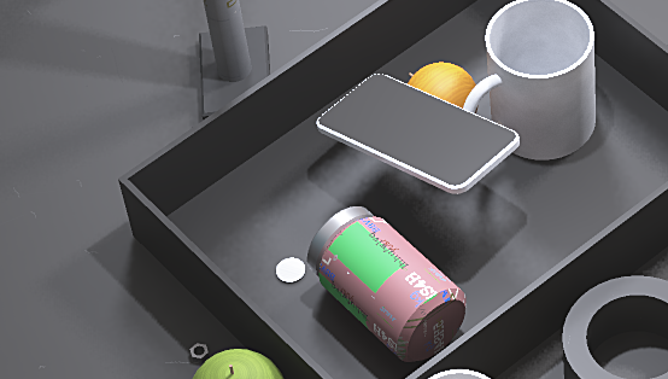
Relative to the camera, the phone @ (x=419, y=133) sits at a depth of 1.98m.
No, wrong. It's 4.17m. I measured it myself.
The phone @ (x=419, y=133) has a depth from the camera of 4.17m.
